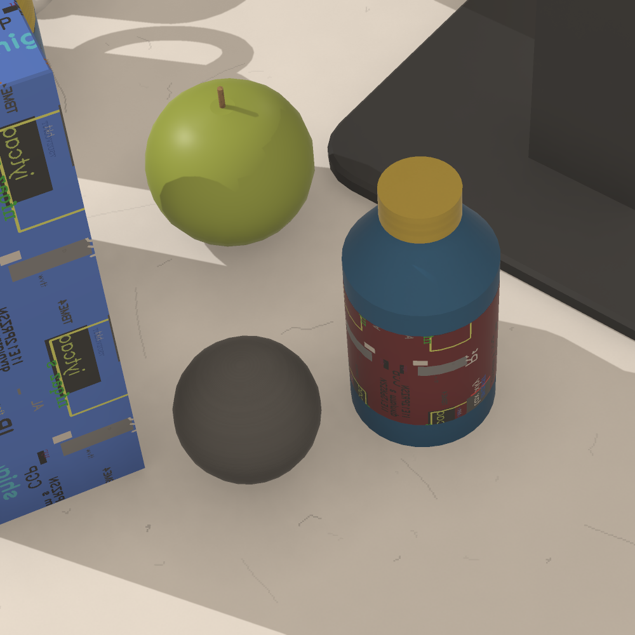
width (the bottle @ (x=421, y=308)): 57 mm.
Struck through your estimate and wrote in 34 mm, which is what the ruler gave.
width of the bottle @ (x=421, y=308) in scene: 34 mm.
